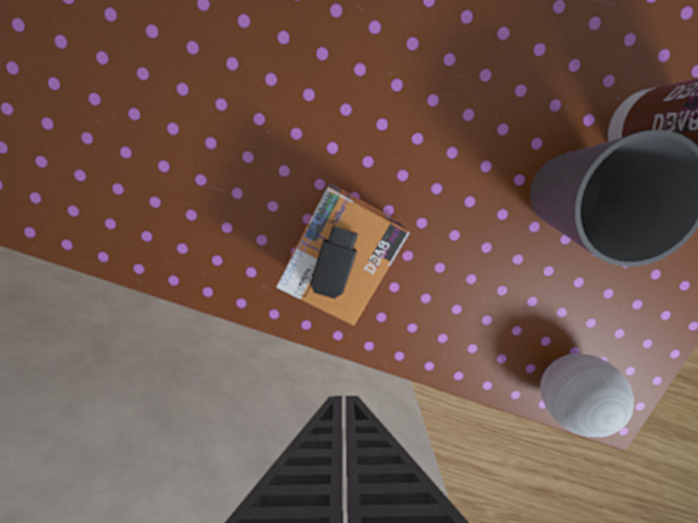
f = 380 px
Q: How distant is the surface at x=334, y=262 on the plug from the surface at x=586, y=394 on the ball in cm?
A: 22cm
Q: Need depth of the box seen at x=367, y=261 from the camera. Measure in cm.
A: 27cm
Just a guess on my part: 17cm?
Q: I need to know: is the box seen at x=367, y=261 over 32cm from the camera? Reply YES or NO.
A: NO
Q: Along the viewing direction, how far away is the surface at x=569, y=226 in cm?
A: 25cm
